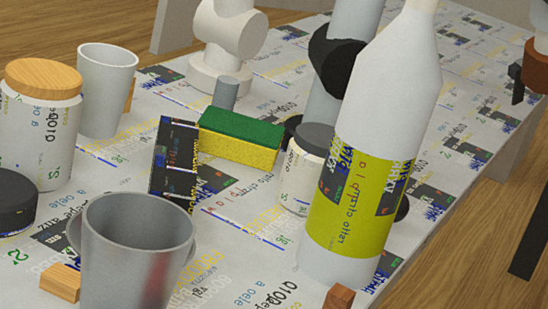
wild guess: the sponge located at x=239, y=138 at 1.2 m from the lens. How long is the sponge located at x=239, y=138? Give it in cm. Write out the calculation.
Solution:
Distance from the camera ≈ 105.5 cm
Edges: (199, 126), (278, 150)
Size in the image = √((278 - 199)² + (150 - 126)²) = 83 px
Focal length ≈ 840 px
Actual size = distance from the camera · size in the image / focal length = 105.5 · 83 / 840 = 10.4 cm
